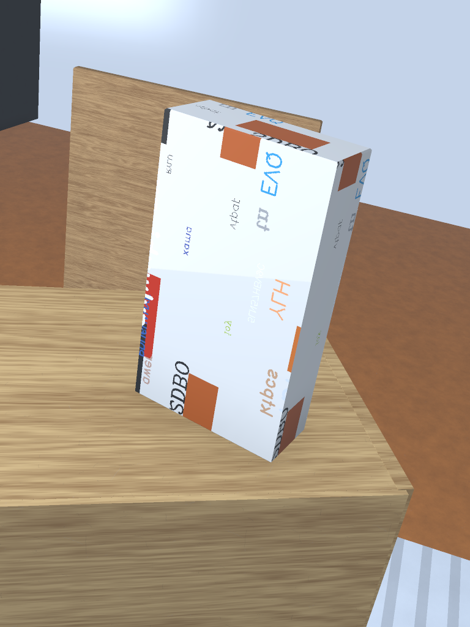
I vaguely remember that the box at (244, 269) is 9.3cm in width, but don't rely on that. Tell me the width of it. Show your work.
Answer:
Depth ≈ 37.4 cm
Edges: (148, 258), (334, 303)
Apparent size = sqrt((334 - 148)^2 + (303 - 258)^2) = 191 px
Focal length ≈ 740 px
Real size = depth * apparent size / focal length = 37.4 * 191 / 740 = 9.7 cm
